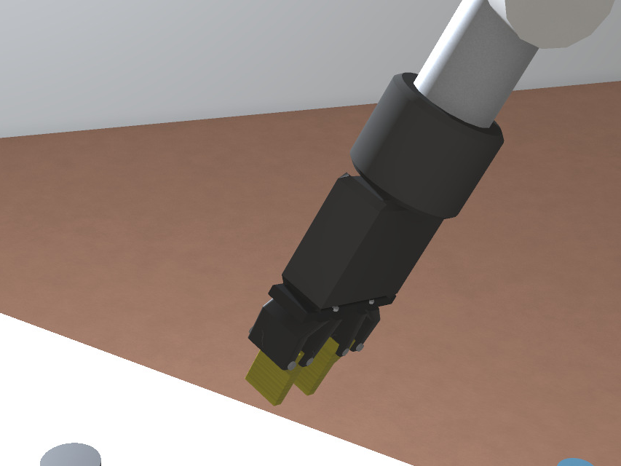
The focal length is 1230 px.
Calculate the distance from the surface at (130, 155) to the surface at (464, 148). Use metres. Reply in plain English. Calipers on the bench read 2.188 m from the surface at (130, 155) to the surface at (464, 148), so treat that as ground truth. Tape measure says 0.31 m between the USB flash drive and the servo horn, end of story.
As the crow flies, the surface at (130, 155) to the surface at (464, 148) is 2.188 m.
